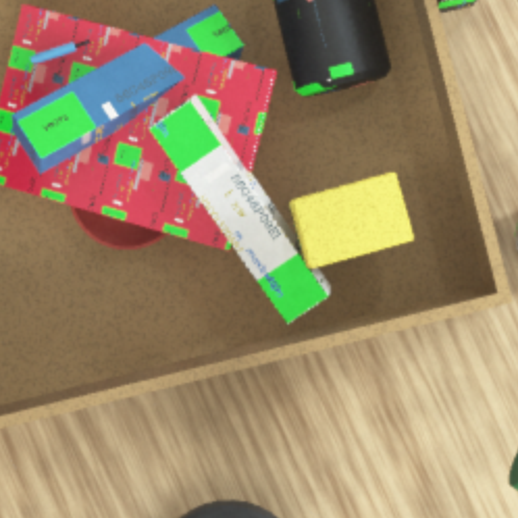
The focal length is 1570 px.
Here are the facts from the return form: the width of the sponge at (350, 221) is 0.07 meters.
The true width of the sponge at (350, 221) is 0.07 meters.
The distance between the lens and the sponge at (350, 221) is 1.6 meters.
